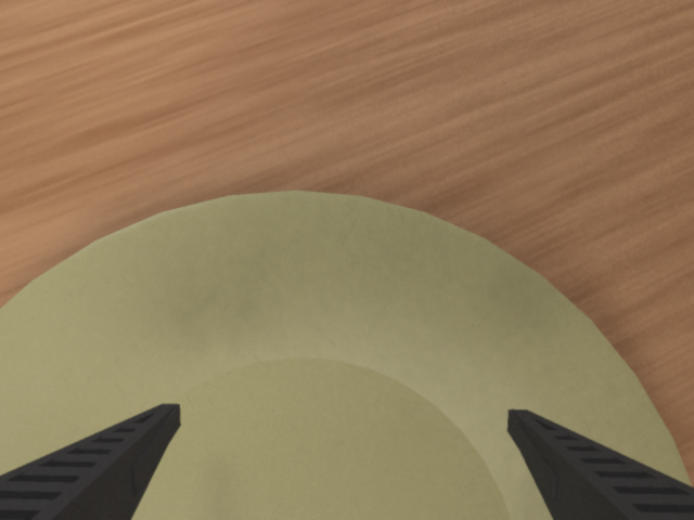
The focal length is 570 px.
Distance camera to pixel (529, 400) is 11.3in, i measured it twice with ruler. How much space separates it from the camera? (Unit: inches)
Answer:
11.3in.
